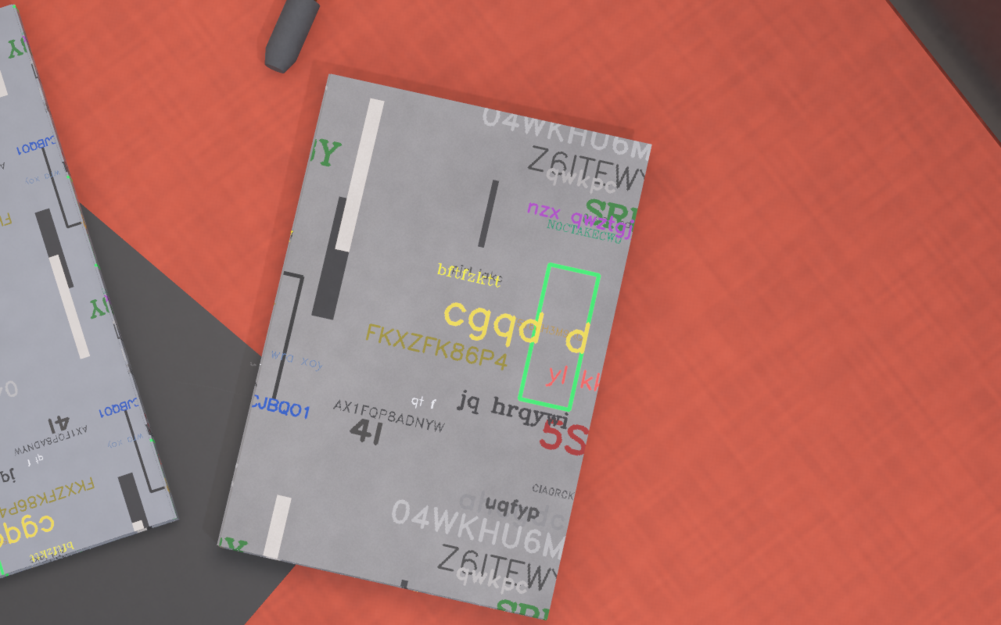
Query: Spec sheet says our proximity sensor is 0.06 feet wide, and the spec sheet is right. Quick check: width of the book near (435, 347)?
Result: 0.5 feet
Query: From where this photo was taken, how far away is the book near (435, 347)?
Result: 4 feet
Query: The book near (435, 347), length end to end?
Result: 0.7 feet
